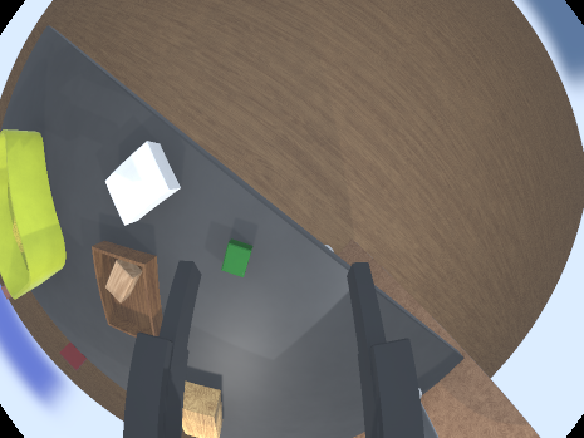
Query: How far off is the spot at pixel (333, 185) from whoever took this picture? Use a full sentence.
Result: Seen from the camera, the spot at pixel (333, 185) lies at a depth of 42.3 inches.
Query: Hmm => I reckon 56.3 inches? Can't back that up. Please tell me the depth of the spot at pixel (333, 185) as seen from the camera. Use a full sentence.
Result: The spot at pixel (333, 185) has a depth from the camera of 42.3 inches.
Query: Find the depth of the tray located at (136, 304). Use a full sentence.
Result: The range from the camera to the tray located at (136, 304) is 8.5 inches.
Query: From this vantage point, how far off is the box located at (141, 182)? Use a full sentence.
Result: Relative to the camera, the box located at (141, 182) sits at a depth of 6.6 inches.
